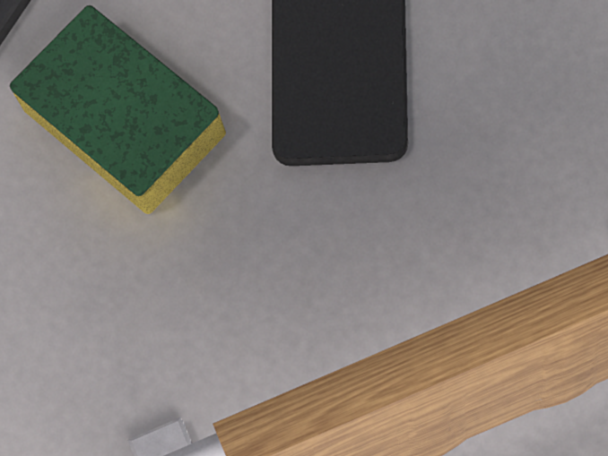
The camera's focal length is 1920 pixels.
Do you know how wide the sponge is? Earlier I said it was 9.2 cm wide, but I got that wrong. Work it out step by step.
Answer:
Depth ≈ 103.4 cm
Edges: (77, 156), (159, 60)
Span in the image = √((159 − 77)² + (156 − 60)²) = 126 px
True span = depth × span in the image / focal length = 103.4 × 126 / 1920 = 6.8 cm
